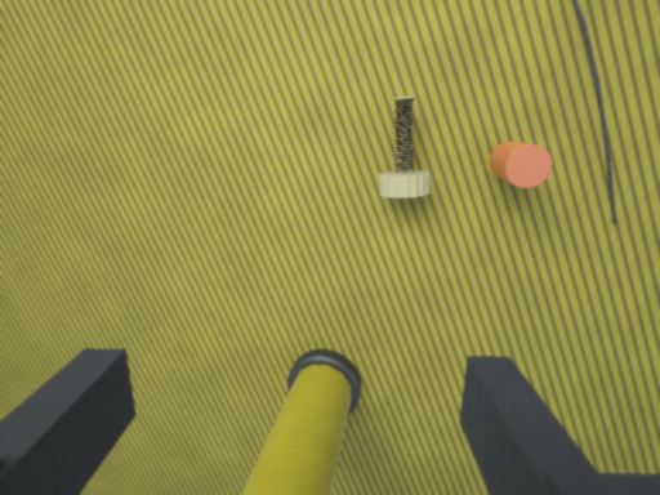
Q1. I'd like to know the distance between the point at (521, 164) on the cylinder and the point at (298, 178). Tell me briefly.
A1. Somewhere around 21.8 cm.

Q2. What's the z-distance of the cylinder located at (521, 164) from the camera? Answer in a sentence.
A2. It's about 30.8 cm away.

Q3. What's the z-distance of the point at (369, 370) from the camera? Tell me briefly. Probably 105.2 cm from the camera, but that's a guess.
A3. 47.3 cm or so.

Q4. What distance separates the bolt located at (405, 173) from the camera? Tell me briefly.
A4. Somewhere near 36.8 cm.

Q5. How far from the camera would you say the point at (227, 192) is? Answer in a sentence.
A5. It's about 44.6 cm away.

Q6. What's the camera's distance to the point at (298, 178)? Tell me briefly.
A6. Around 42.5 cm.

